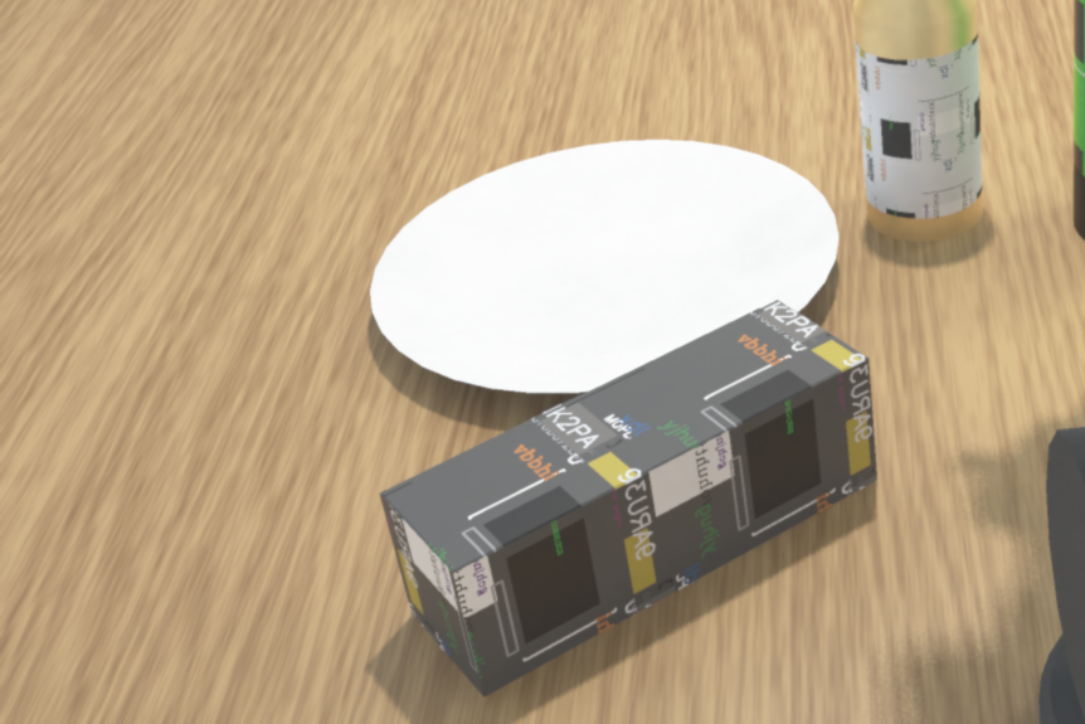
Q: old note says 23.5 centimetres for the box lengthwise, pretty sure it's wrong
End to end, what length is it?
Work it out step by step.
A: Distance ≈ 78.1 cm
Opposite edges: (409, 606), (869, 376)
Size in pixels = √((869 - 409)² + (606 - 376)²) = 514 px
Focal length ≈ 1780 px
Real size = distance × size in pixels / focal length = 78.1 × 514 / 1780 = 22.6 cm
